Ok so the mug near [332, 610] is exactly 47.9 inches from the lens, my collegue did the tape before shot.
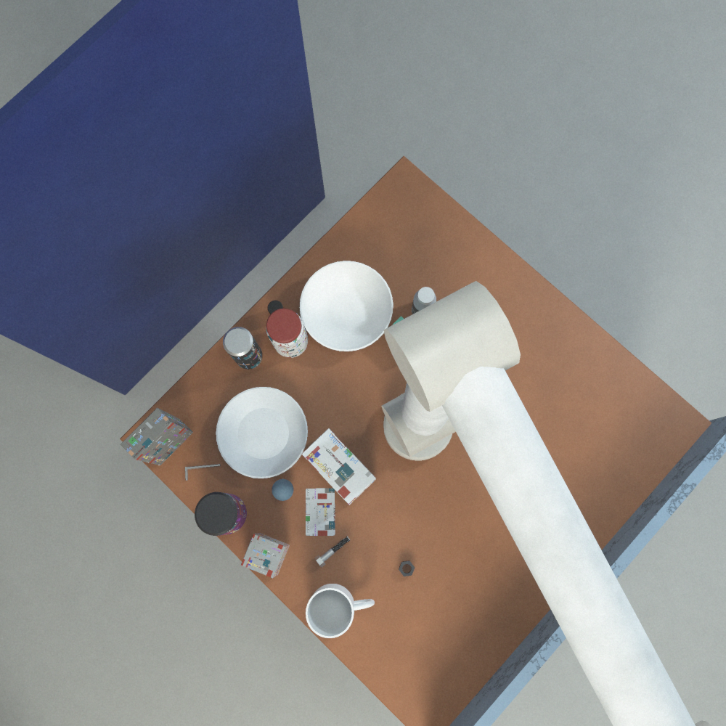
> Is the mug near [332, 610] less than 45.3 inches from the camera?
No
